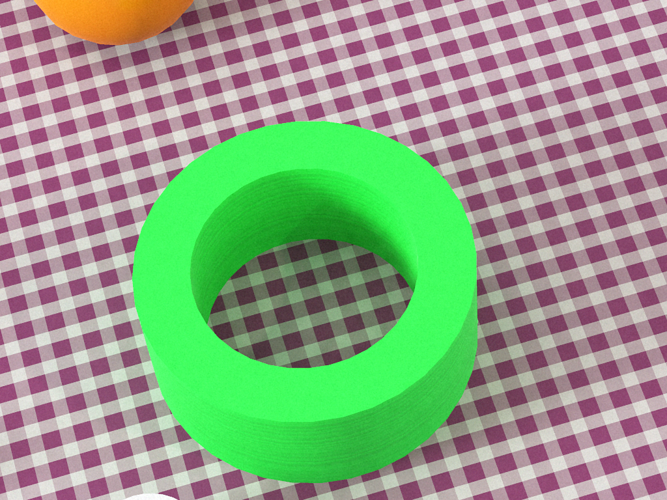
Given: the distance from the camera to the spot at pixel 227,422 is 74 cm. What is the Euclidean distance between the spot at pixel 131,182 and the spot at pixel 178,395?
10.9 cm.

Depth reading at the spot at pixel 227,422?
74 cm.

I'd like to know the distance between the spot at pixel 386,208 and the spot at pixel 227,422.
9.4 cm.

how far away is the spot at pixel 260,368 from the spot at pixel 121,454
7.1 cm.

